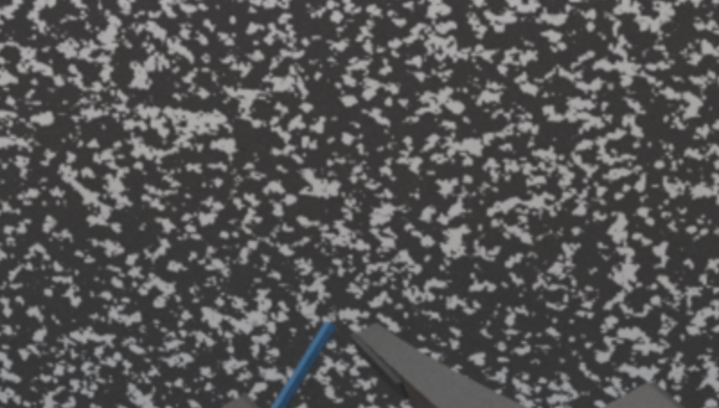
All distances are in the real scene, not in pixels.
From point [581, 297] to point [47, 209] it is 18.4 centimeters.
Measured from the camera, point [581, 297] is 111 centimeters away.
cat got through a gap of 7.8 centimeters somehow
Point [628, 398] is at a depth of 64.6 centimeters.
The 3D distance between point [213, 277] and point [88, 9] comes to 11.5 centimeters.
